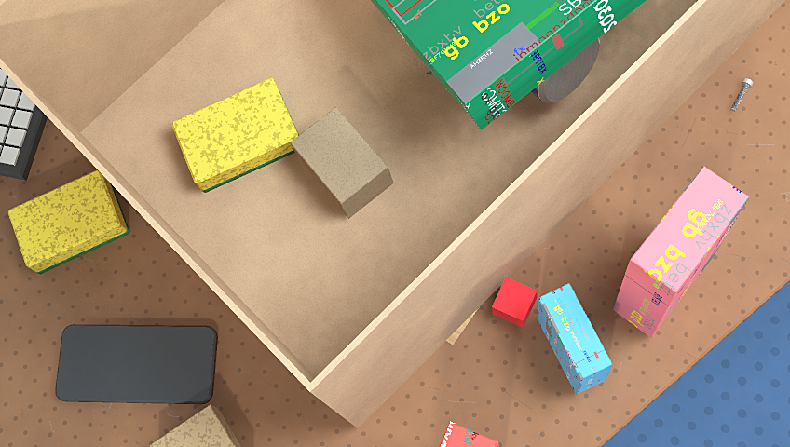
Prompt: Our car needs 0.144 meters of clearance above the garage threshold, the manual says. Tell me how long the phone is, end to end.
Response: 0.144 meters.

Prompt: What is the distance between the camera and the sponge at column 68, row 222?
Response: 1.01 meters.

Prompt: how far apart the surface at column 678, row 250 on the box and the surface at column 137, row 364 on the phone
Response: 0.486 meters.

